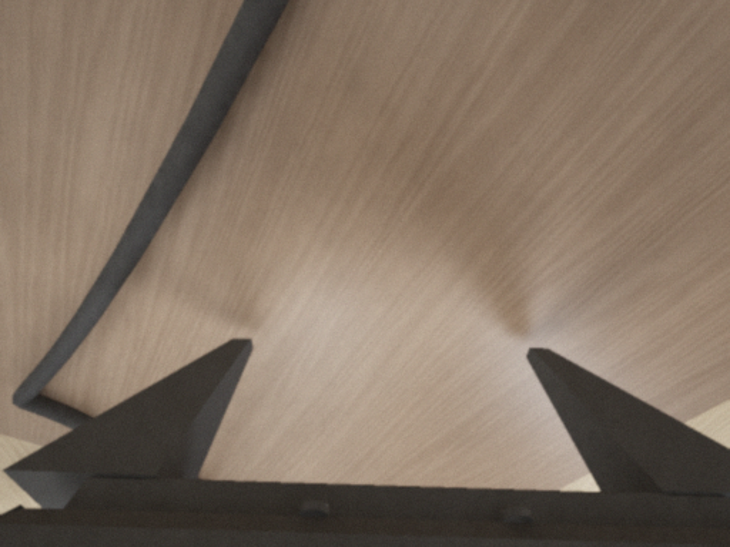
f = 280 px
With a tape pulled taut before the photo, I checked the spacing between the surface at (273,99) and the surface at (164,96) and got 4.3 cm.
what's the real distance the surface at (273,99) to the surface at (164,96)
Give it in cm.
4.3 cm
